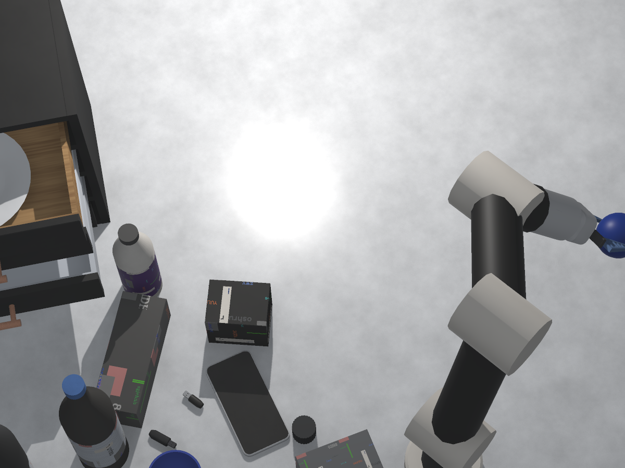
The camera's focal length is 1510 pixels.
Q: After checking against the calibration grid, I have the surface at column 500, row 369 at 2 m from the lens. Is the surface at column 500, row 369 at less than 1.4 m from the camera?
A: no
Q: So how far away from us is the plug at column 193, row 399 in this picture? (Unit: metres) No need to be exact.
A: 2.5 m
